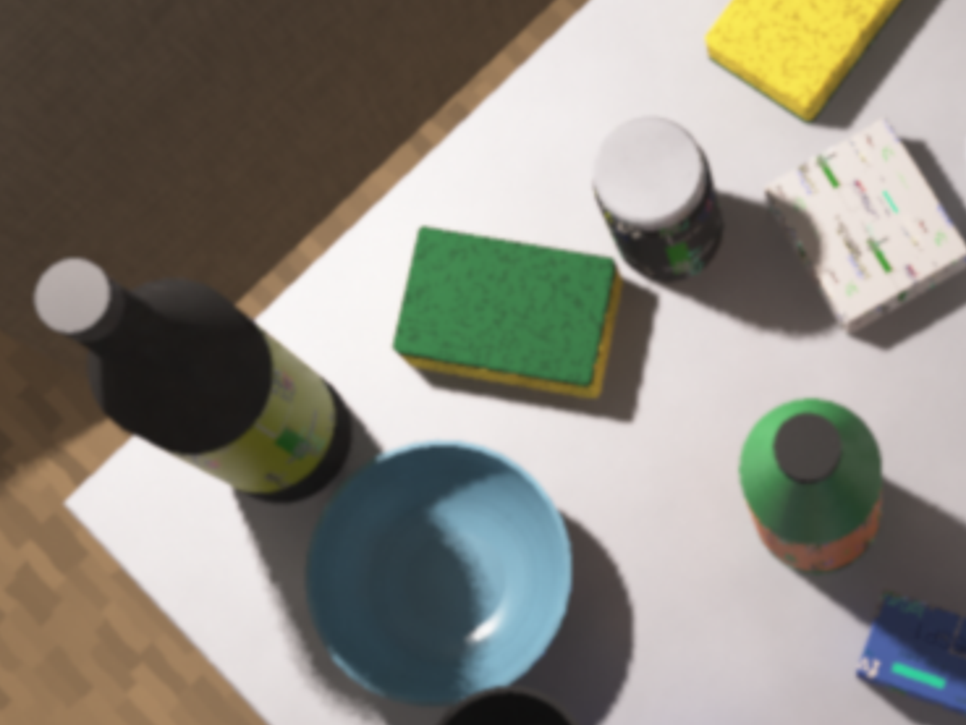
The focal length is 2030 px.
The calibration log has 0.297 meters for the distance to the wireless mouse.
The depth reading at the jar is 1 meter.
